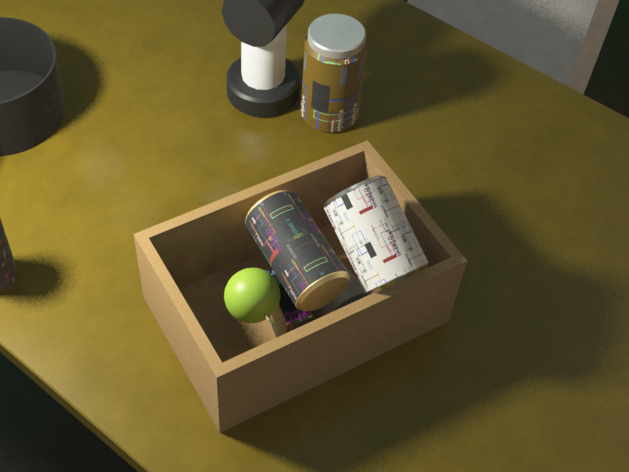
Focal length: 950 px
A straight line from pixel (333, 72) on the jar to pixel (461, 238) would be 26.4 centimeters long.
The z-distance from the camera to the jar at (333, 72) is 120.4 centimeters.
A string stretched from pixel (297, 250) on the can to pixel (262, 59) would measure 36.1 centimeters.
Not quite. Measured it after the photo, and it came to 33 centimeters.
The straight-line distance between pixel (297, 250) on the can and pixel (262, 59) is 33 centimeters.
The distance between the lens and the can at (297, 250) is 90.5 centimeters.
